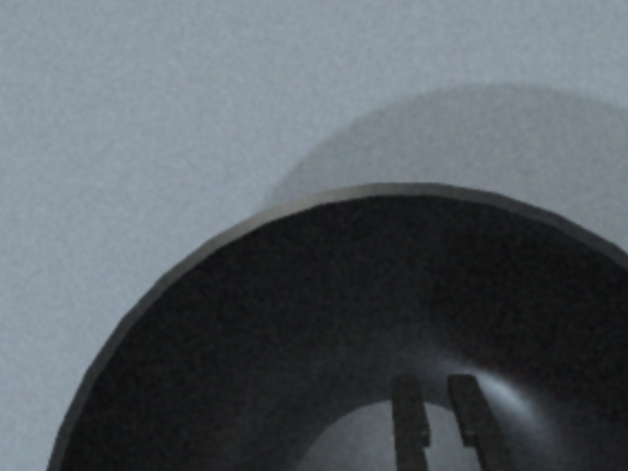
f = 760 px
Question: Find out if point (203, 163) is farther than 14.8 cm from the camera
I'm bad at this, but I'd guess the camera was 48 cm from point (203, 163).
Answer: yes

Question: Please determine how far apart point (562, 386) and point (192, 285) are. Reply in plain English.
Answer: Estimated: 9.5 cm.

